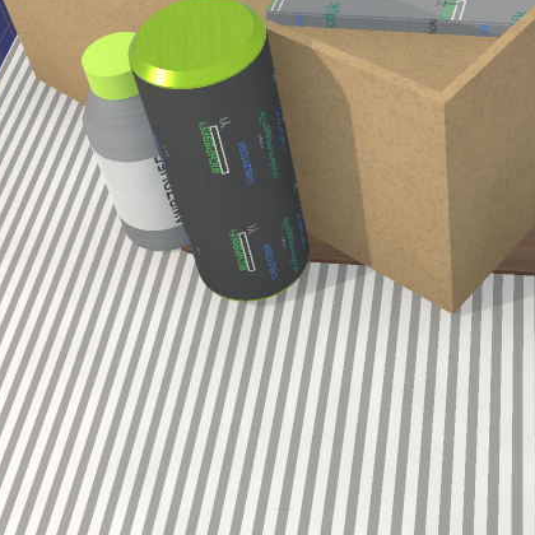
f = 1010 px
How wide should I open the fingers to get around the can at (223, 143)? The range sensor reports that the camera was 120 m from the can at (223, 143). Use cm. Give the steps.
120 m can't be right, so I'll go by the picture.
Distance from the camera ~ 40.3 cm
Edge pixels: (164, 169), (285, 129)
Size in the image = sqrt((285 - 164)**2 + (169 - 129)**2) = 127 px
Physical size = distance from the camera * size in the image / focal length = 40.3 * 127 / 1010 = 5.1 cm
